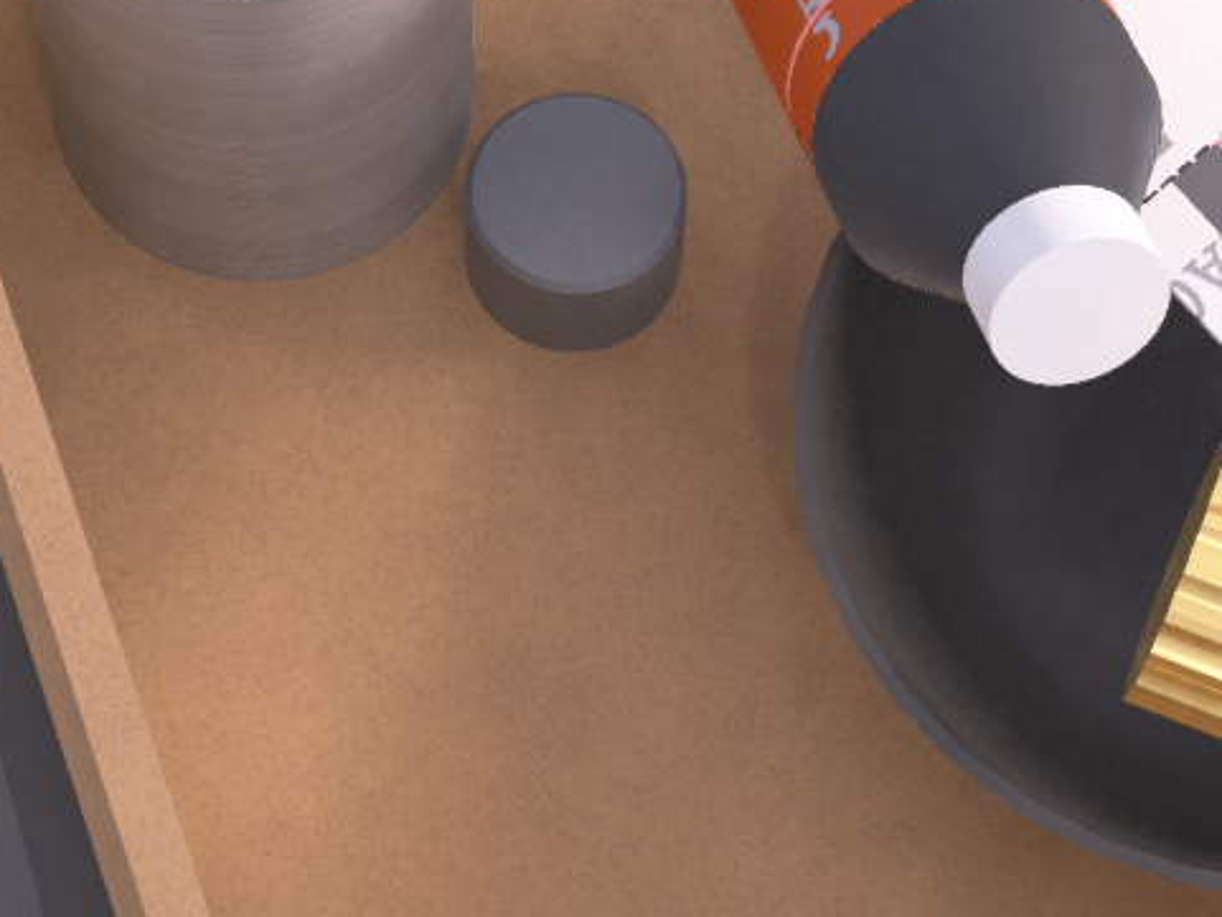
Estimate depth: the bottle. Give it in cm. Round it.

84 centimetres

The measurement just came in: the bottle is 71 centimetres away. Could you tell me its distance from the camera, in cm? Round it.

71 centimetres

